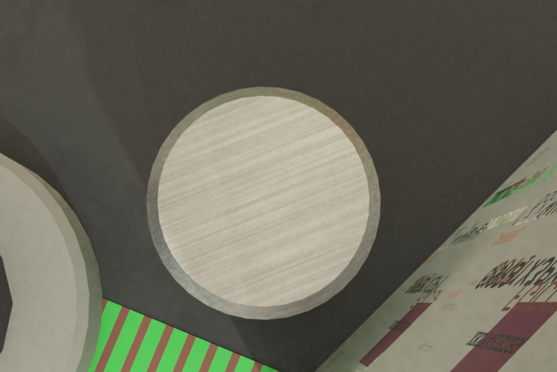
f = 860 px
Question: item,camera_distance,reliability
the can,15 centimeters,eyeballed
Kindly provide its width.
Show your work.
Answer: Depth: about 27.1 cm
Opposite edges: (159, 255), (367, 151)
Span in the image = sqrt((367 - 159)^2 + (255 - 151)^2) = 233 px
Actual span = depth * span in the image / focal length = 27.1 * 233 / 860 = 7.3 cm
